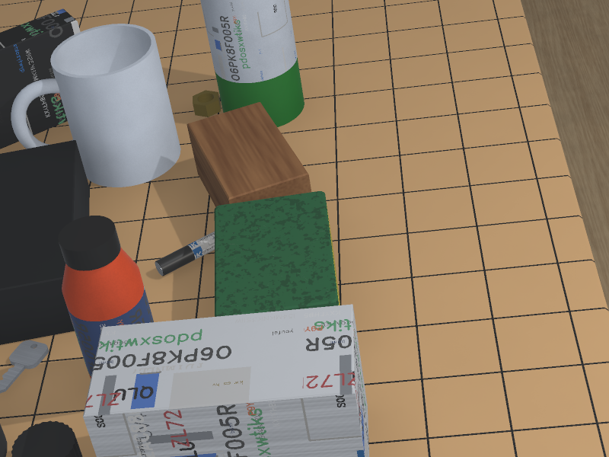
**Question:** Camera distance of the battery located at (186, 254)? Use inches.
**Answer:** 30.9

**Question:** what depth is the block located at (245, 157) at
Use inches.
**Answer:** 31.5

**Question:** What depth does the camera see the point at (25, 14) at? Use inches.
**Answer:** 43.4

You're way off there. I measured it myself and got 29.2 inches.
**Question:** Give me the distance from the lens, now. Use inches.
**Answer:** 29.2

